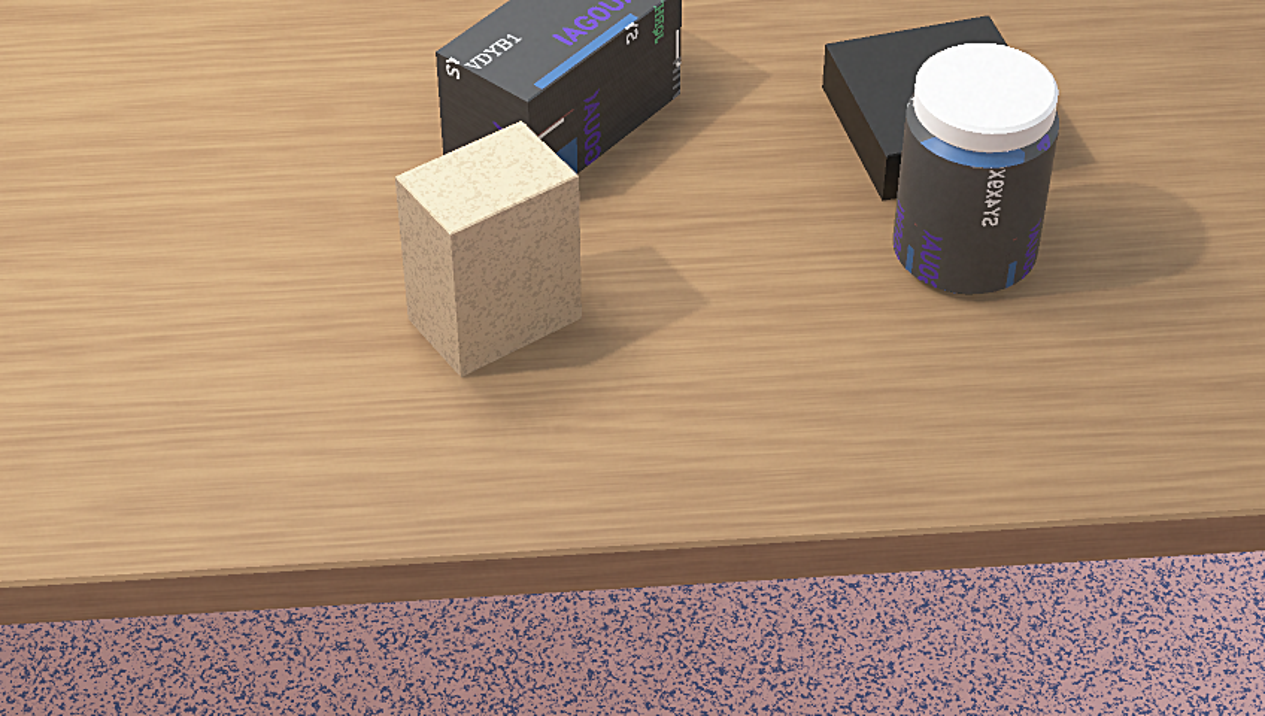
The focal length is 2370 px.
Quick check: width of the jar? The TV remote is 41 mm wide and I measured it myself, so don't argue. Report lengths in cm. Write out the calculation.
Depth ~ 112.4 cm
Edge pixels: (901, 160), (1050, 176)
Size in pixels = sqrt((1050 - 901)**2 + (176 - 160)**2) = 150 px
True size = depth * size in pixels / focal length = 112.4 * 150 / 2370 = 7.1 cm
